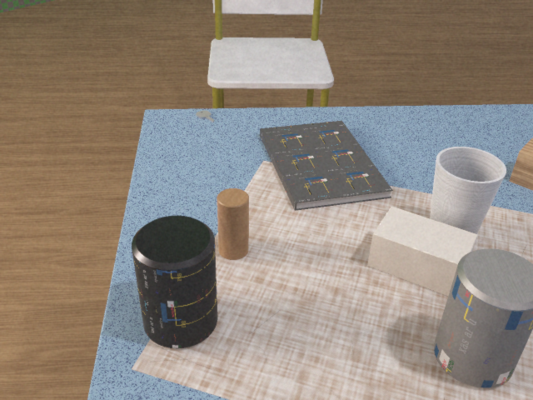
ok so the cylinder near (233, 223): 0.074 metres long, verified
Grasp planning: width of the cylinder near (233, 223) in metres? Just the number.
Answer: 0.03
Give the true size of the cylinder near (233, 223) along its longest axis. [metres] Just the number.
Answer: 0.074
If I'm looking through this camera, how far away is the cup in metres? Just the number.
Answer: 0.549
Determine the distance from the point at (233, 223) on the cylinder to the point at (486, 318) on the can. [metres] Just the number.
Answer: 0.245
